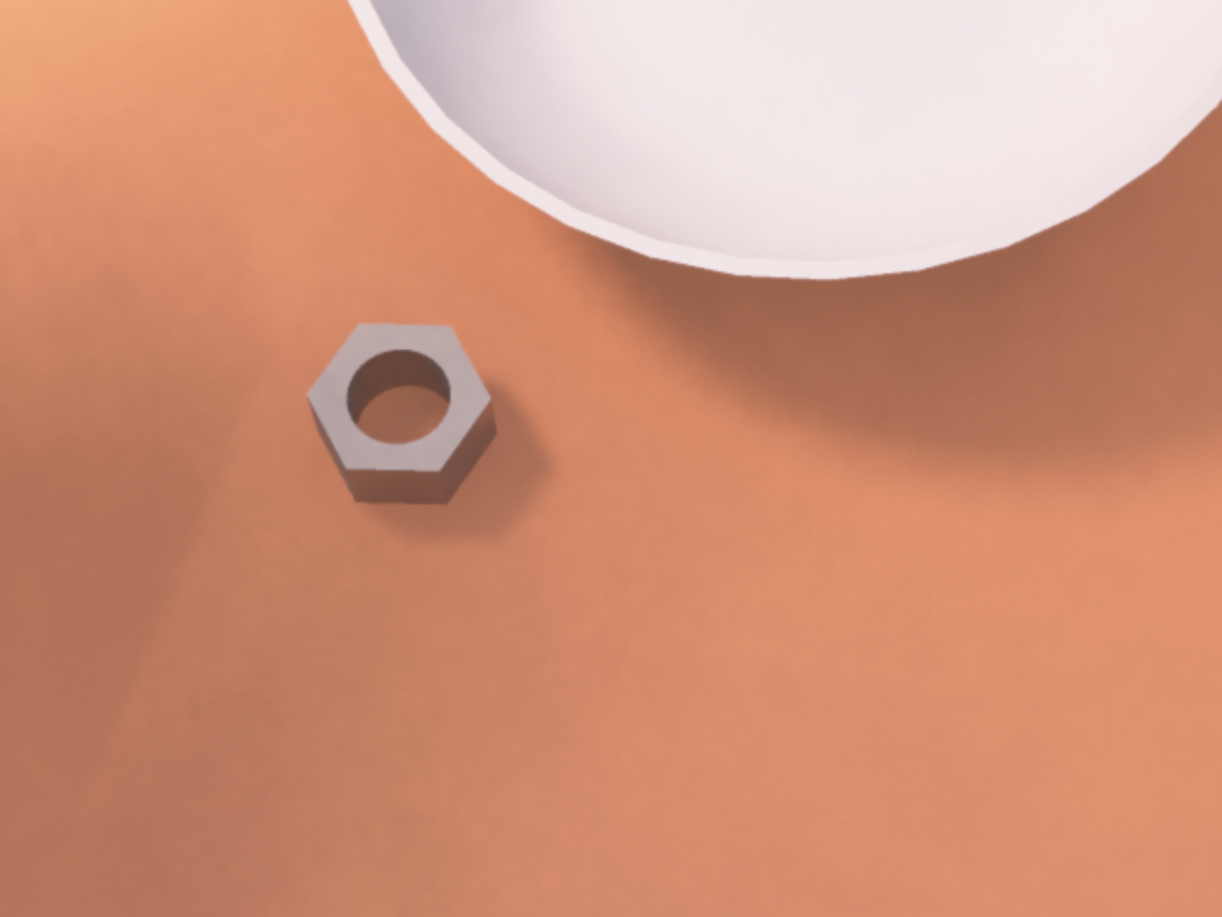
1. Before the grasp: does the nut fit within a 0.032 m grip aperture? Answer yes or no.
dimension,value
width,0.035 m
no
